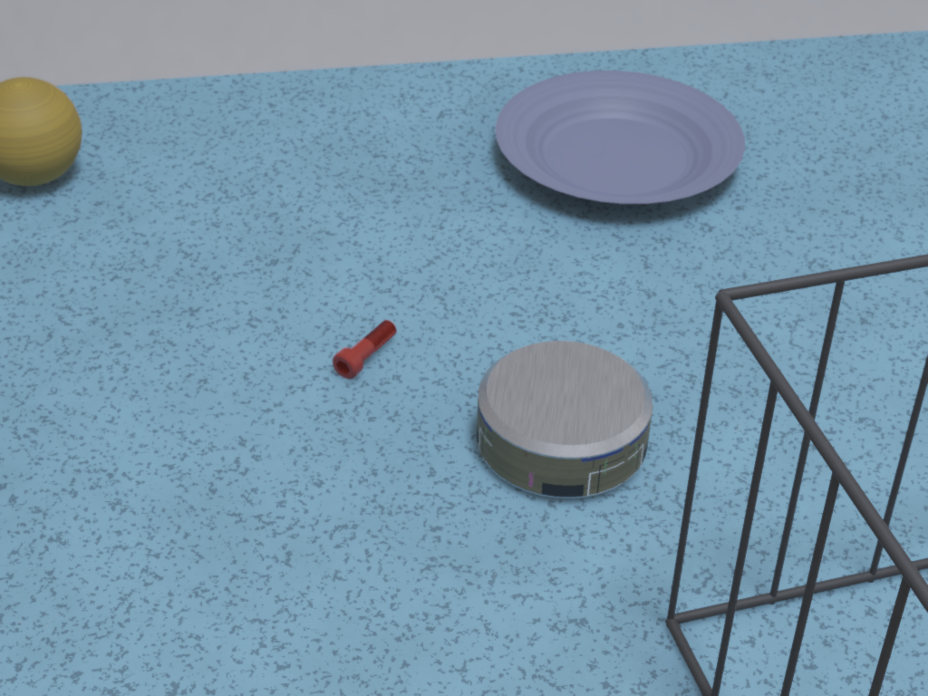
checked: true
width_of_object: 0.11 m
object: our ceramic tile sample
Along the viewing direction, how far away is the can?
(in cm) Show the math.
Physical size ≈ 8.3 cm
Edges: (477, 419), (651, 419)
Size in the image = 651 − 477 = 174 px
Focal length ≈ 1600 px
Depth = focal length × physical size ÷ size in the image = 1600 × 8.3 ÷ 174 = 76.3 cm
